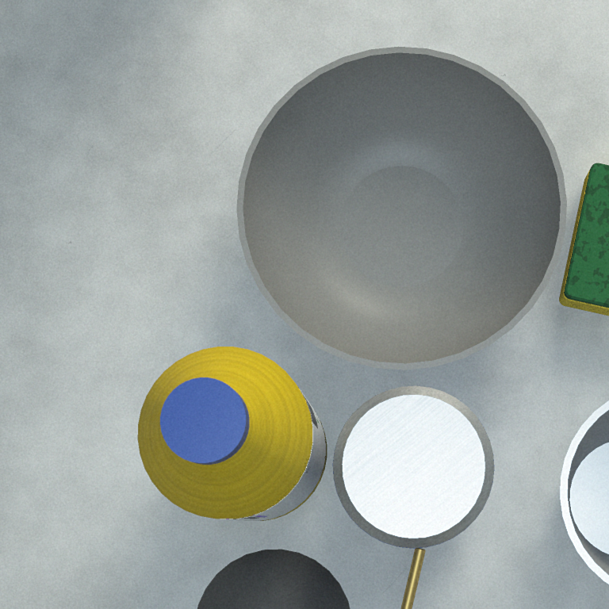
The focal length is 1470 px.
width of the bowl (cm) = 15.3
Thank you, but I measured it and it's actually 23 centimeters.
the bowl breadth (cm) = 23
